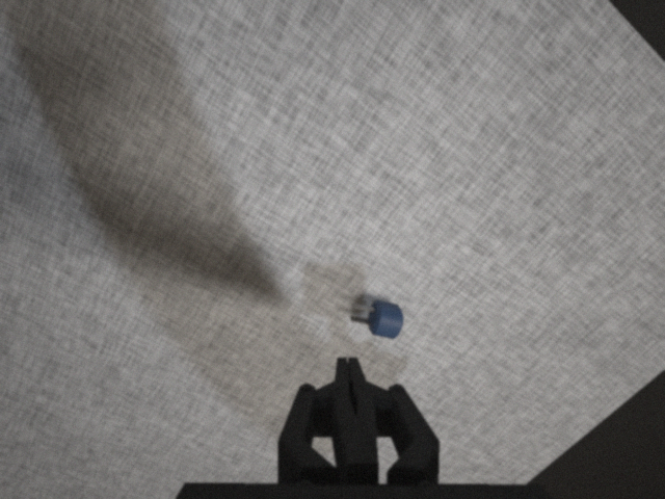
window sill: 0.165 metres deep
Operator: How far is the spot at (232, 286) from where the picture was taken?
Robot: 0.223 metres
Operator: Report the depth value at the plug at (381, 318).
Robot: 0.205 metres
